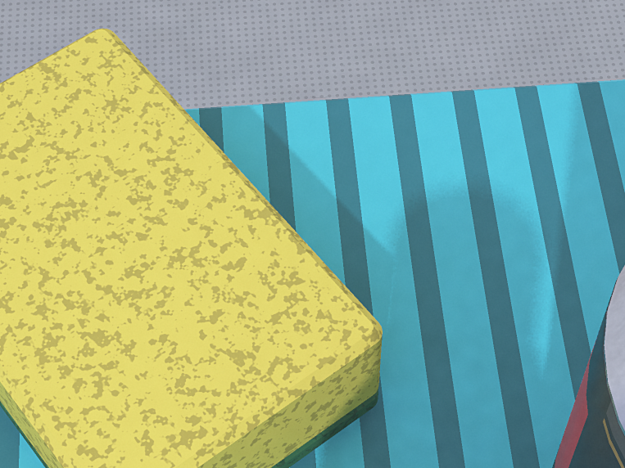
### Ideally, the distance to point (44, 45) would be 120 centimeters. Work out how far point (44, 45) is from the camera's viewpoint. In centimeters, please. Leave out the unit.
153.4

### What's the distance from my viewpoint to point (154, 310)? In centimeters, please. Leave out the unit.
30.4

